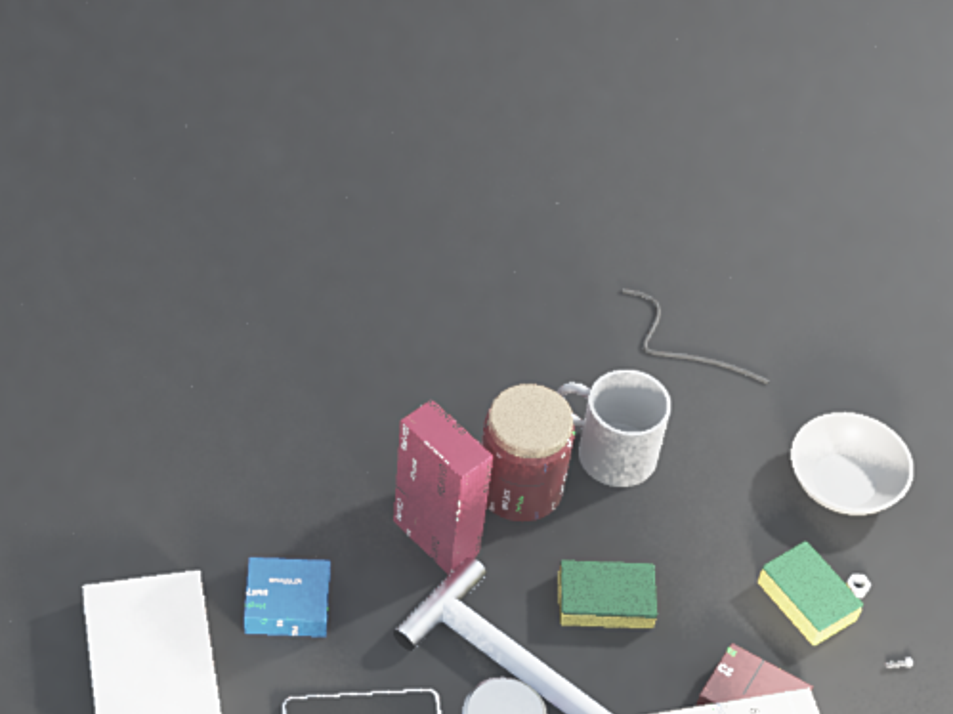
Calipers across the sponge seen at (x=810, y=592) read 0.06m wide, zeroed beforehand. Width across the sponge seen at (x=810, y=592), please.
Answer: 0.06m.
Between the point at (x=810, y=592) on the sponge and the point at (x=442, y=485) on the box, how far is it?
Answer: Approximately 0.37m.
